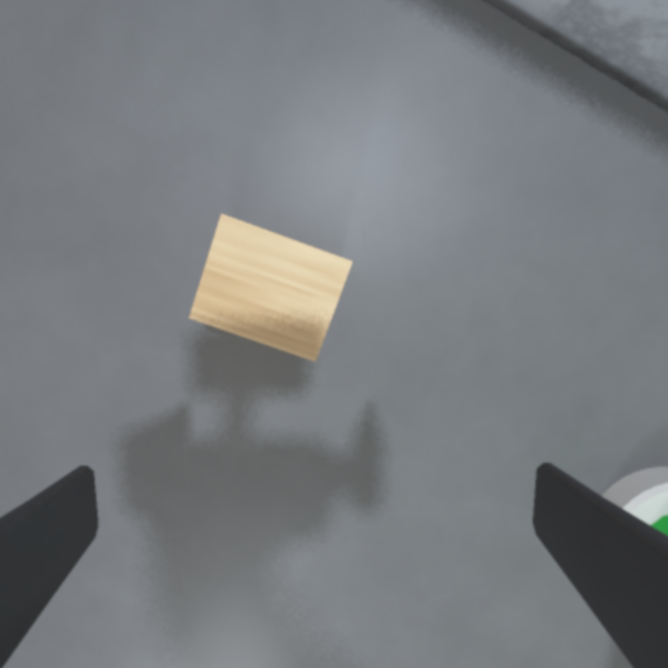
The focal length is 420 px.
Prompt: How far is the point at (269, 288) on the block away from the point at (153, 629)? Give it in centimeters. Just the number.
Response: 27.3

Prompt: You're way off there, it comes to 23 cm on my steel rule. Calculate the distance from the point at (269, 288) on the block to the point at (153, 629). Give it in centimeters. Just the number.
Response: 23

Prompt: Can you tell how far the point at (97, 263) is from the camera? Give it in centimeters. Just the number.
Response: 20.7

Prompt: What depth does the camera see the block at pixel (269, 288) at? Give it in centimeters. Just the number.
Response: 15.3

